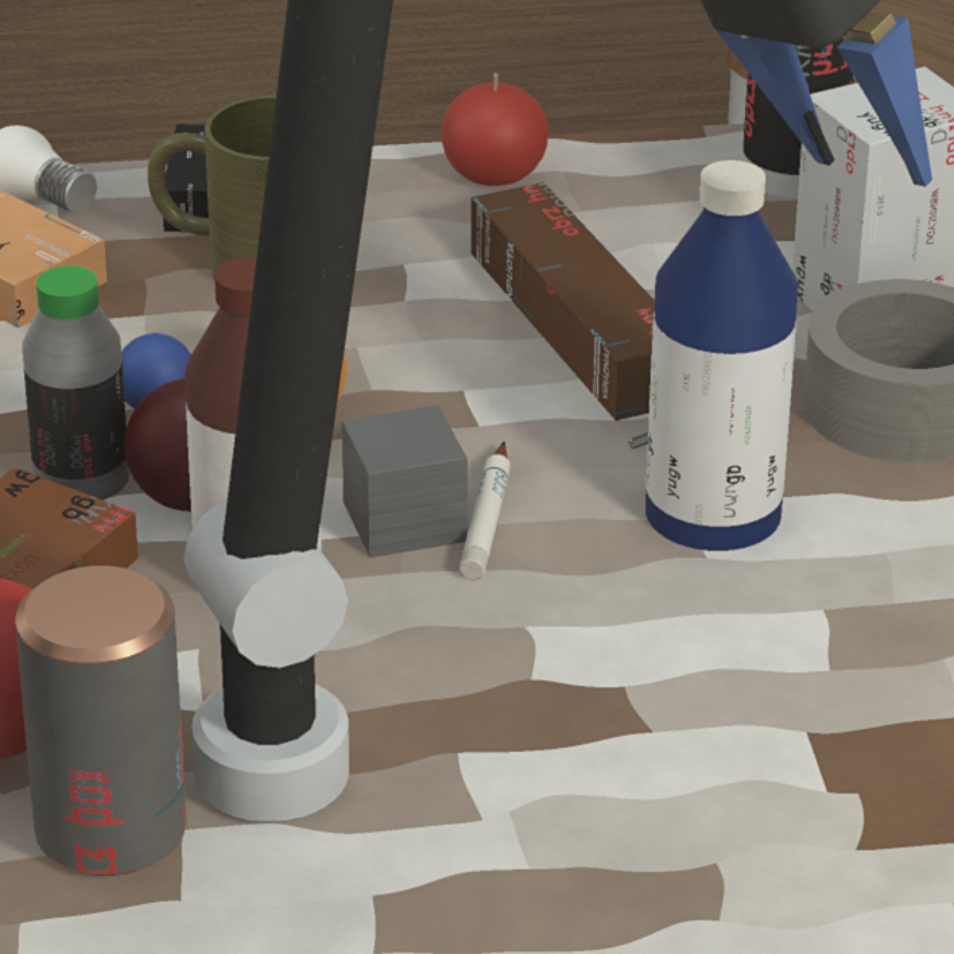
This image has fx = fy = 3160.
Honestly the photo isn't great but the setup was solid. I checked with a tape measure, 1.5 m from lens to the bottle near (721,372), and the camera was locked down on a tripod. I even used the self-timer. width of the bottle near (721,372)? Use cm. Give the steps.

Depth = 150.0 cm (your figure)
Edges: (653, 352), (793, 359)
Apparent size = √((793 - 653)² + (359 - 352)²) = 140 px
Real size = depth × apparent size / focal length = 150.0 × 140 / 3160 = 6.6 cm
